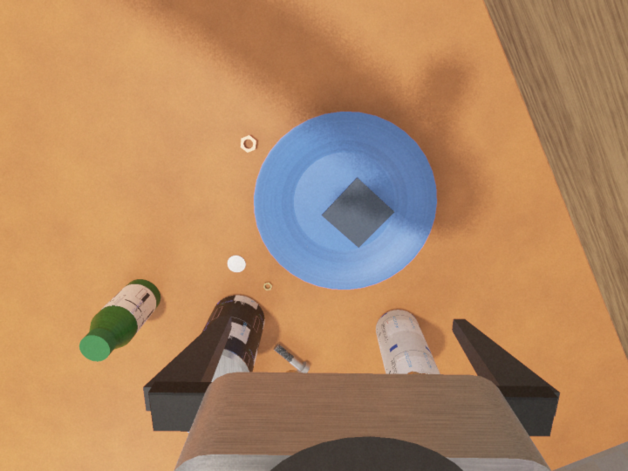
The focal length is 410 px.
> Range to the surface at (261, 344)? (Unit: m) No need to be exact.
Roughly 0.53m.
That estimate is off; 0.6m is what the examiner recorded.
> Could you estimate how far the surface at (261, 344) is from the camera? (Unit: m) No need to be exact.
The answer is 0.6m.
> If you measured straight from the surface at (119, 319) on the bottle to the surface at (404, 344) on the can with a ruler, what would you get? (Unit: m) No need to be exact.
Straight line: 0.34m.
